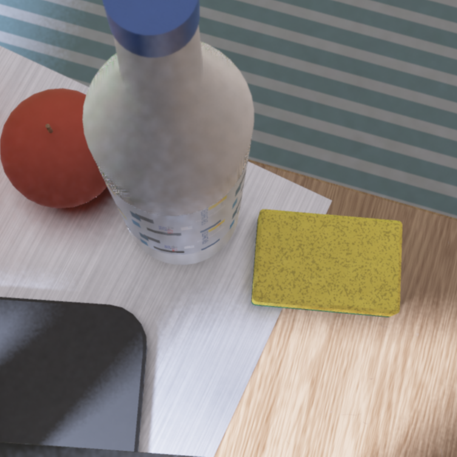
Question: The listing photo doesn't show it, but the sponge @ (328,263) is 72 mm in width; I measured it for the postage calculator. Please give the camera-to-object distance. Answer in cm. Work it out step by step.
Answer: Physical span = 7.2 cm (your figure)
Endpoints: (324, 311), (332, 215)
Apparent span = √((332 − 324)² + (311 − 215)²) = 96 px
Focal length ≈ 820 px
Distance from the camera = focal length × physical span / apparent span = 820 × 7.2 / 96 = 61.5 cm
